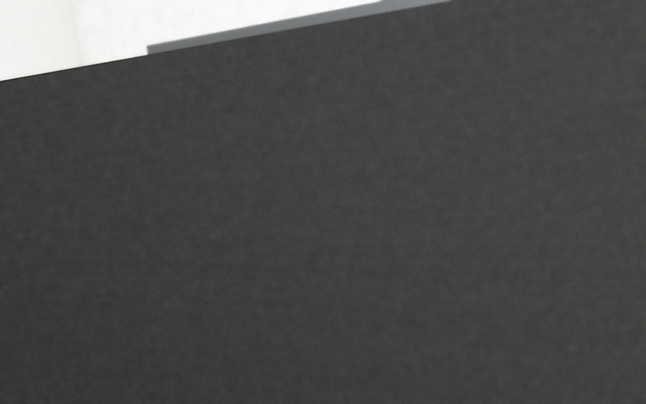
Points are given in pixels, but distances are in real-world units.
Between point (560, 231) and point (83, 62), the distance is 3499mm.
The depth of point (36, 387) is 224mm.
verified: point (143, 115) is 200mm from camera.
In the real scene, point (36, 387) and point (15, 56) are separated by 3425mm, point to point.
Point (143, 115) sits 200mm from the camera.
